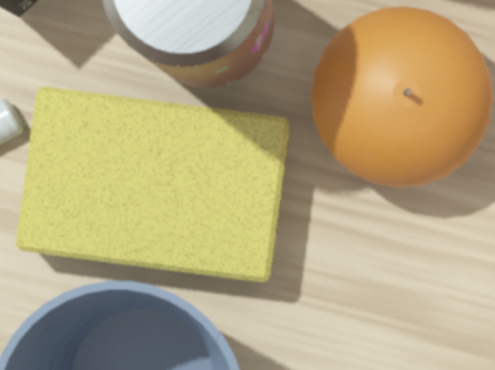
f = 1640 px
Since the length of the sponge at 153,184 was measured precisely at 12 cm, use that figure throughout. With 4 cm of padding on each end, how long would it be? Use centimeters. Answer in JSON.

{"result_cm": 20}

